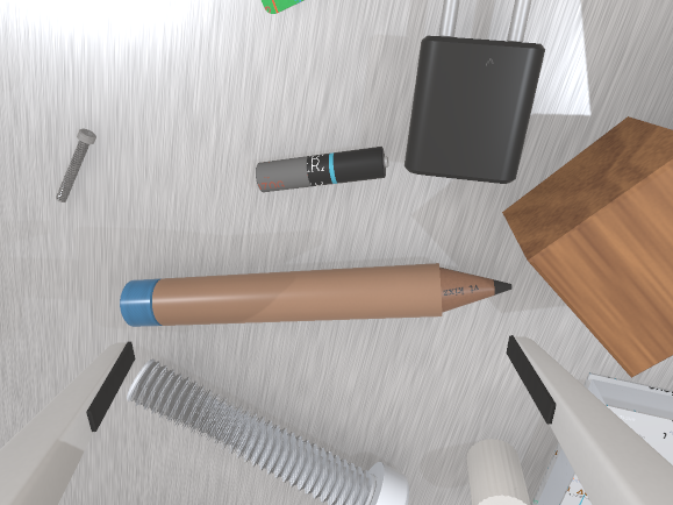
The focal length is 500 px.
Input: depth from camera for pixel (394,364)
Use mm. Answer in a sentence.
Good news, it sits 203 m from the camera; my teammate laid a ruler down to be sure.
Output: That 203 m doesn't fit this picture. I'd estimate 203 millimetres.
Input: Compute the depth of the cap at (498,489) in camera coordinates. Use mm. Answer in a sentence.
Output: I'd say 185 millimetres.
